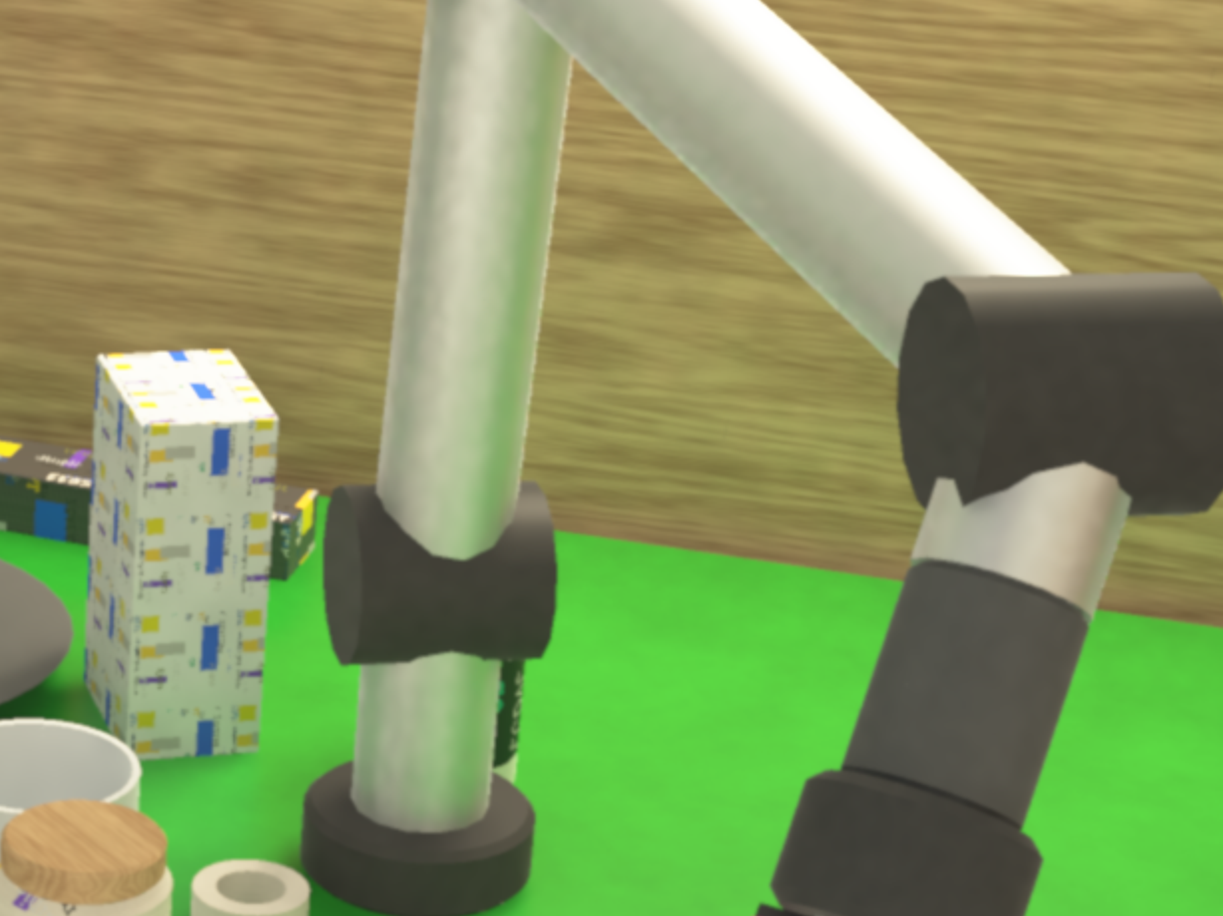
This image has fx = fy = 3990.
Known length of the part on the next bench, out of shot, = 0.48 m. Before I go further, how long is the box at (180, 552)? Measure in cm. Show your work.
Depth ~ 195.5 cm
Opposite edges: (172, 757), (189, 353)
Size in pixels = sqrt((189 - 172)**2 + (757 - 353)**2) = 404 px
Physical size = depth * size in pixels / focal length = 195.5 * 404 / 3990 = 19.8 cm
